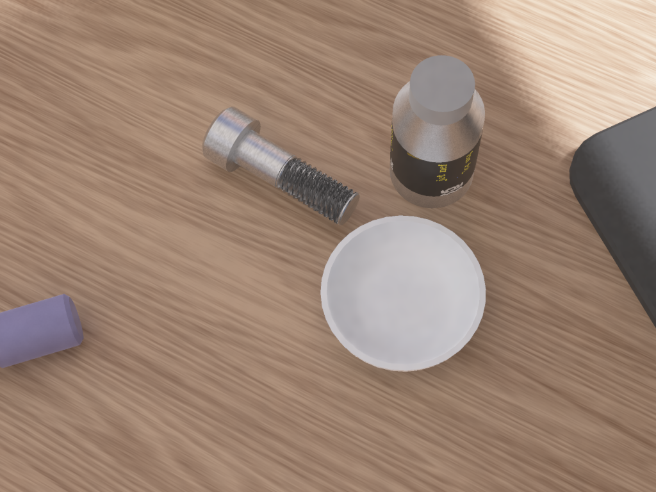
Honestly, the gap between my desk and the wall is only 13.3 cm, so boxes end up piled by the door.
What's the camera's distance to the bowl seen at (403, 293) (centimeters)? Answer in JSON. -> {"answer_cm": 61.5}
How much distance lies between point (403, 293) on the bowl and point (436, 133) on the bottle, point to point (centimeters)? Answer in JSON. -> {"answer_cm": 8.9}
